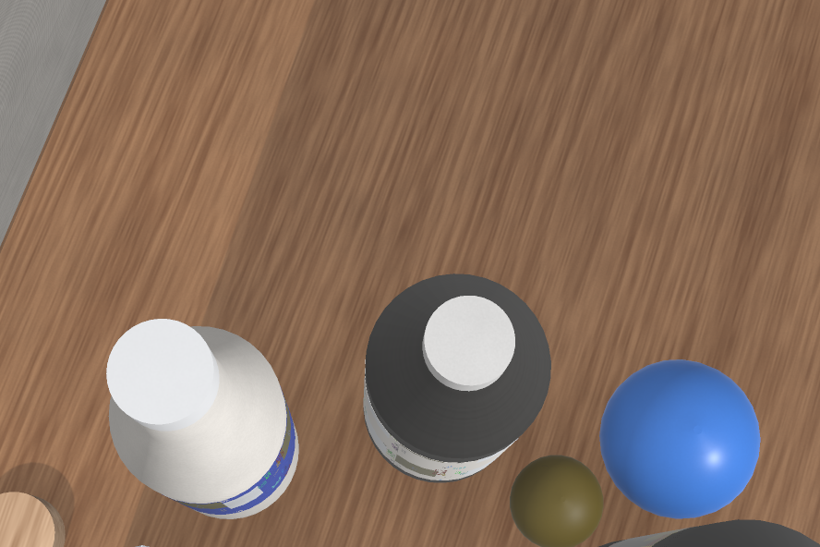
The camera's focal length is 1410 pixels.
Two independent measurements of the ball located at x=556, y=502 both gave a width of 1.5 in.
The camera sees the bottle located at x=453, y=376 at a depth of 17.8 in.
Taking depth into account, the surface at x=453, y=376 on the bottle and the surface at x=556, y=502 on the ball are 5.6 in apart.
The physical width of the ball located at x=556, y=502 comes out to 1.5 in.
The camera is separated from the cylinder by 22.8 in.
